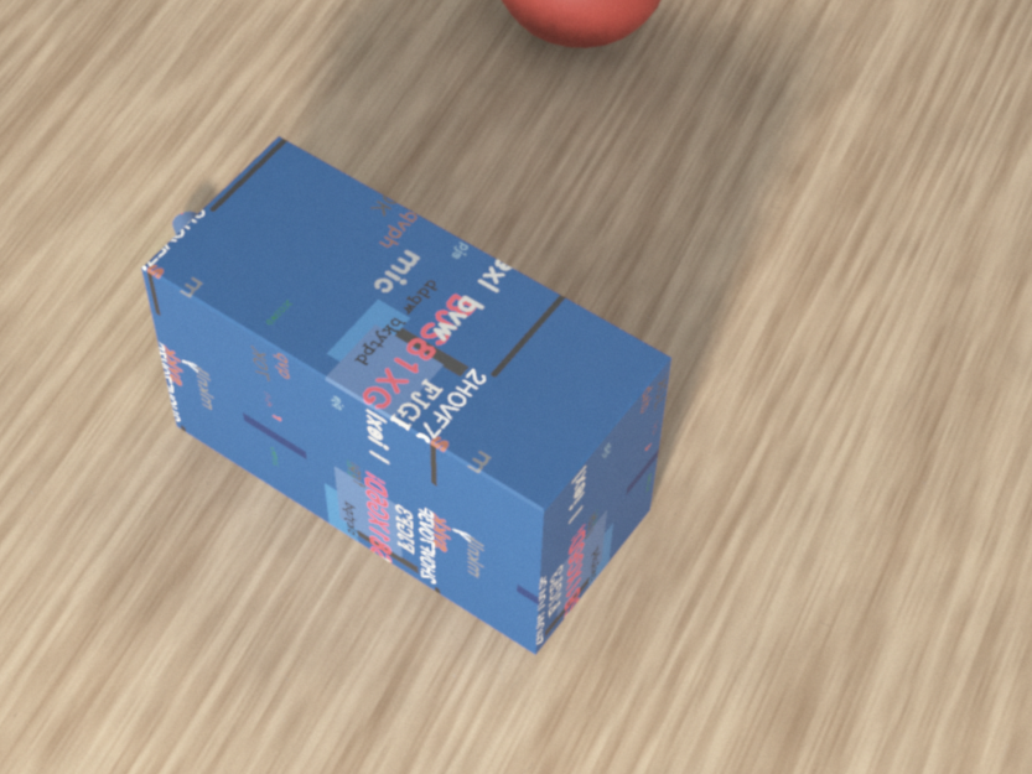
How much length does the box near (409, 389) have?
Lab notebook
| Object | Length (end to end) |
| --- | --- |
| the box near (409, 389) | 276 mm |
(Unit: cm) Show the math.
Real size ≈ 27.6 cm (your figure)
There's nothing to calculate: the length is 27.6 cm.
